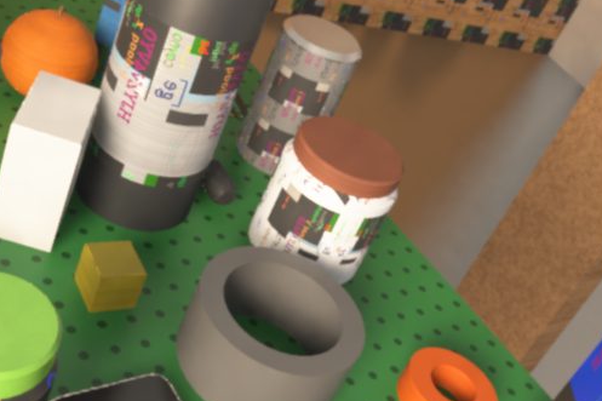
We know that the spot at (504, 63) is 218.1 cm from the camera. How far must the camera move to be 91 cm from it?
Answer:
127.1 cm.
